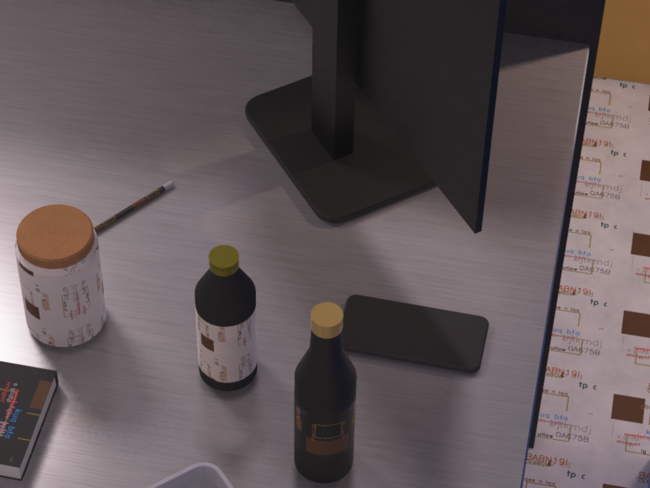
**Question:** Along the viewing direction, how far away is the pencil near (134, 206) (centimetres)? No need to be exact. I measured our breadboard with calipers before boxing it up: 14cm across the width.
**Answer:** about 220cm

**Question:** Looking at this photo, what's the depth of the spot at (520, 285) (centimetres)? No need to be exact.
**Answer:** about 214cm

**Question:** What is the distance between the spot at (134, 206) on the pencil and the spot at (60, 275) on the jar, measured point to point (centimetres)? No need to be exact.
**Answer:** about 24cm

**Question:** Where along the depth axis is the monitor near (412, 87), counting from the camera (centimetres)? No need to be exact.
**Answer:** about 204cm

